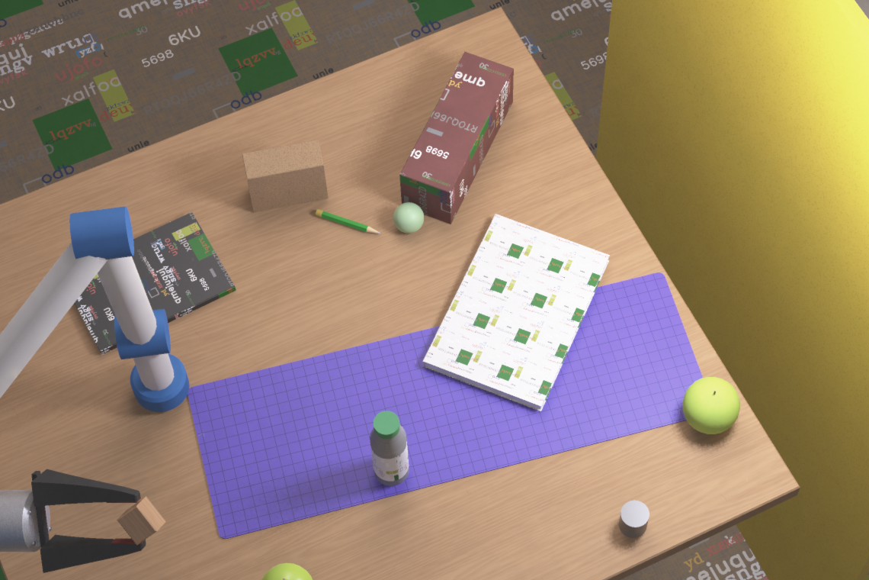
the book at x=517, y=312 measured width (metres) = 0.16
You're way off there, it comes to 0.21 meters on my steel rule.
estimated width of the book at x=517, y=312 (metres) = 0.21
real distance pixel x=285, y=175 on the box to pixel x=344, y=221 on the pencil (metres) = 0.13
